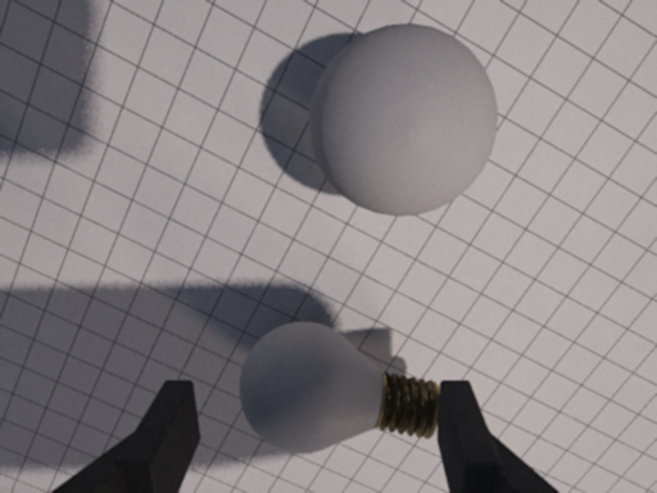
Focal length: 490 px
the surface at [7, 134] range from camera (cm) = 13.9
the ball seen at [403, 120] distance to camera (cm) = 9.4
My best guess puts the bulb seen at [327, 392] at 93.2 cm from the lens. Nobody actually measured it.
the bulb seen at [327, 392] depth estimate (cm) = 12.6
